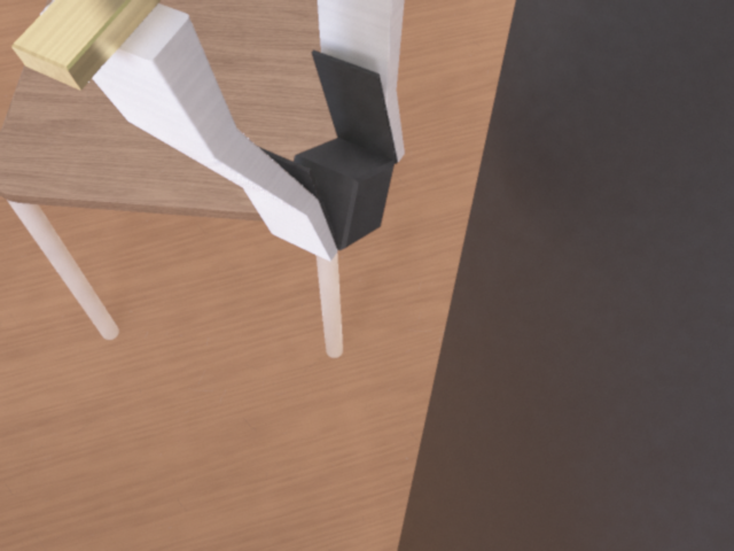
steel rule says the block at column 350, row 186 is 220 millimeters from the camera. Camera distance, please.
220 millimeters
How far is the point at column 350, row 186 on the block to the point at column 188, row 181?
688 millimeters
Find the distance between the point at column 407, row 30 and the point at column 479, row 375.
1329 millimeters
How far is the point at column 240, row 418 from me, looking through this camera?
1182 millimeters
